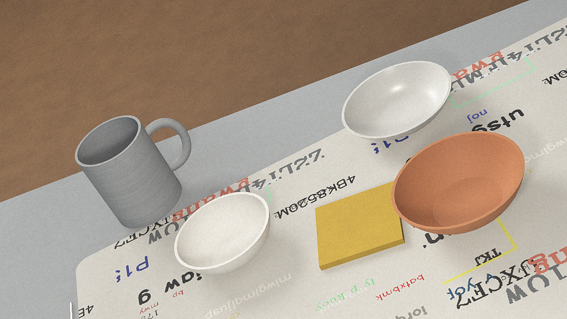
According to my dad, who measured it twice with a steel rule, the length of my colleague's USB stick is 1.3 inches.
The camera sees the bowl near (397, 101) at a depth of 44 inches.
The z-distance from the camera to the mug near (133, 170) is 43.7 inches.
